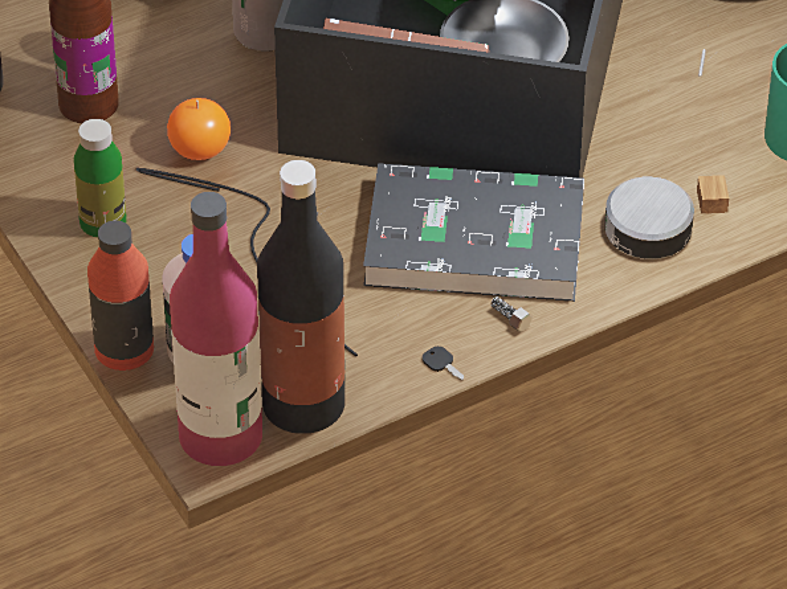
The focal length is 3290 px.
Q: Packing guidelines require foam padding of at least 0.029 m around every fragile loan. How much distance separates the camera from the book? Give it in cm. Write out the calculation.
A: Real span ≈ 20.0 cm
Edges: (370, 224), (579, 239)
Apparent span = √((579 − 370)² + (239 − 224)²) = 210 px
Distance from the camera = focal length × real span ÷ apparent span = 3290 × 20.0 ÷ 210 = 313.3 cm
